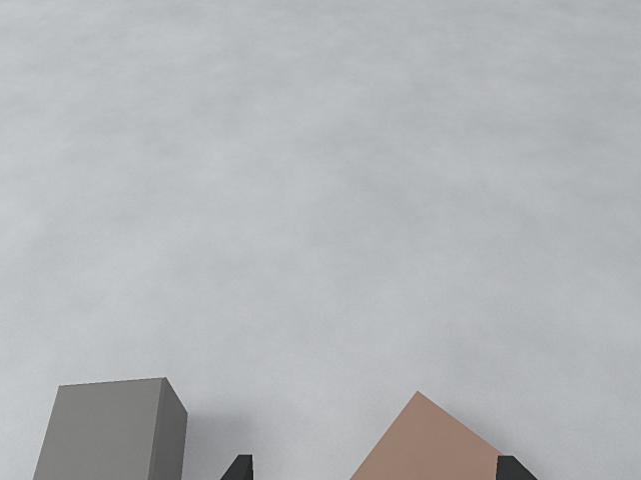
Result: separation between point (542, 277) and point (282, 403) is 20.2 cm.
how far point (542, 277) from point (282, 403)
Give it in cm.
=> 20.2 cm
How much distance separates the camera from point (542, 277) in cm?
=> about 34.7 cm
